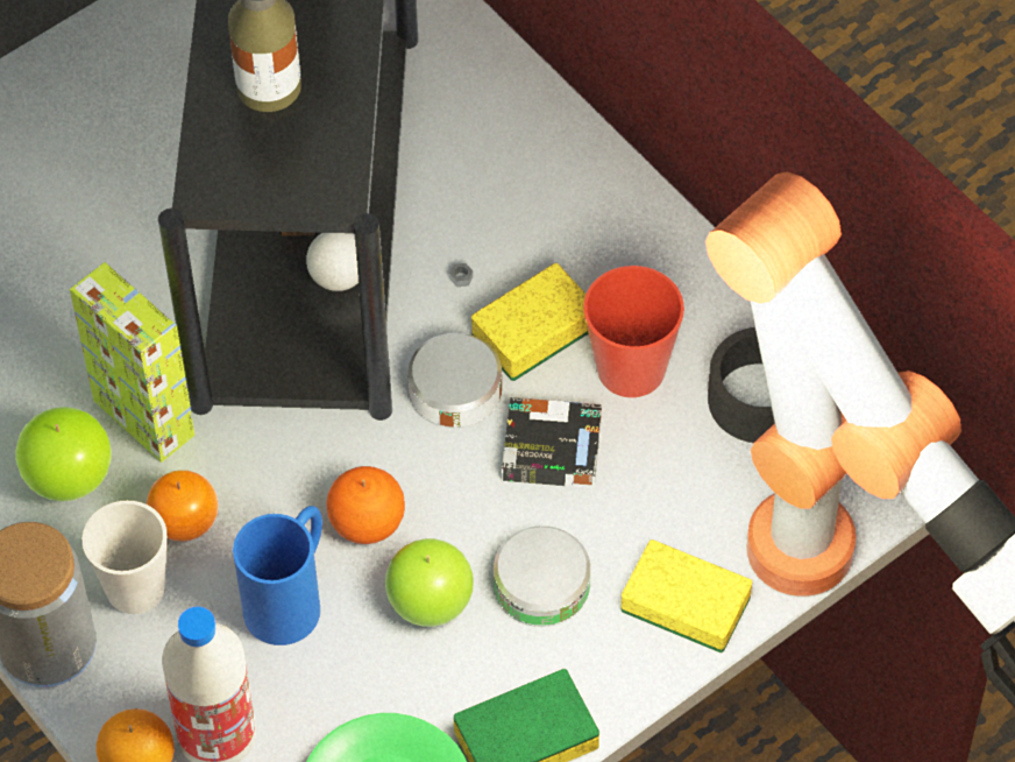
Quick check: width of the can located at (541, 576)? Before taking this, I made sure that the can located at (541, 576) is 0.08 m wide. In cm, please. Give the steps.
Physical size ≈ 8.0 cm (given)
No estimate is needed, so the answer is 8.0 cm.
